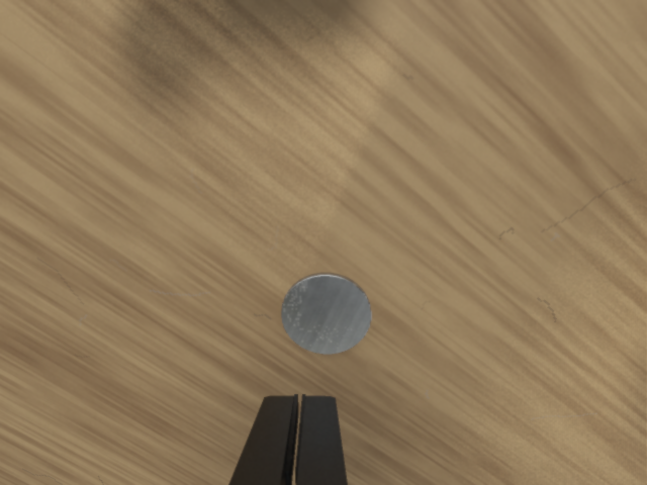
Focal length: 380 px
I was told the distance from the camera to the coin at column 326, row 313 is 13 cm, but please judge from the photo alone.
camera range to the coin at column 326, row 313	9.8 cm
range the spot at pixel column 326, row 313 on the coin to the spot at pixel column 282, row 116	5 cm
